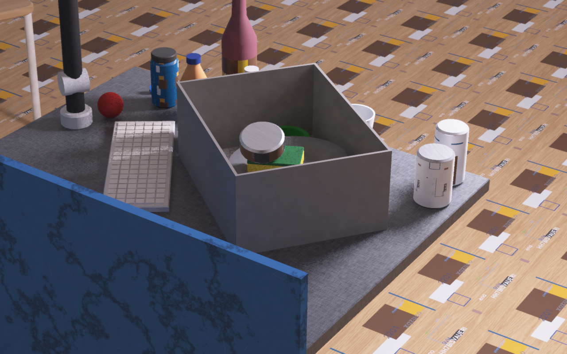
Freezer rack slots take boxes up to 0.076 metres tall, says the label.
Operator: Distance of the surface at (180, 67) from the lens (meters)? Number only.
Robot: 4.89
